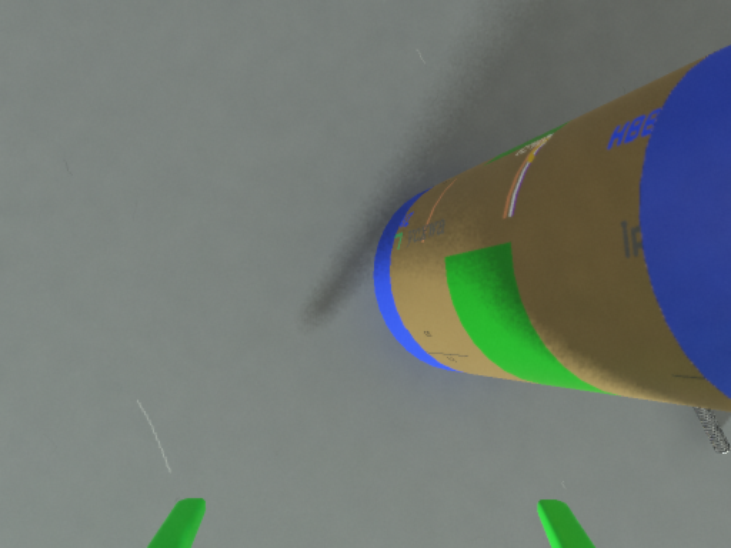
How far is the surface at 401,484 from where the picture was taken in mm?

208 millimetres.

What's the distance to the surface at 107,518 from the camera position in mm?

178 millimetres.

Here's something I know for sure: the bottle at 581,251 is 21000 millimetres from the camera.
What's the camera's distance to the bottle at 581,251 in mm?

It looks closer to 111 millimetres, so I'd double-check that 21000 millimetres.

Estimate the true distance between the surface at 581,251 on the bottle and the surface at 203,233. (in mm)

121 millimetres.

